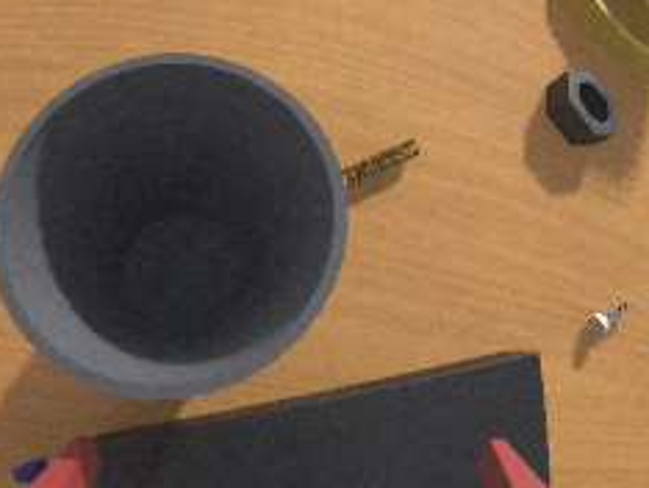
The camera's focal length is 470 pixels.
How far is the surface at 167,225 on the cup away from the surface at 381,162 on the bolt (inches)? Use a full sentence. A string stretched from the surface at 167,225 on the cup to the surface at 381,162 on the bolt would measure 3.5 in.
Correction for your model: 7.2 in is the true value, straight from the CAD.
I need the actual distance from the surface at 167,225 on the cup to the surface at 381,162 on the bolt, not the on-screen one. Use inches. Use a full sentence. Measured in 3D, the distance from the surface at 167,225 on the cup to the surface at 381,162 on the bolt is 7.2 in.
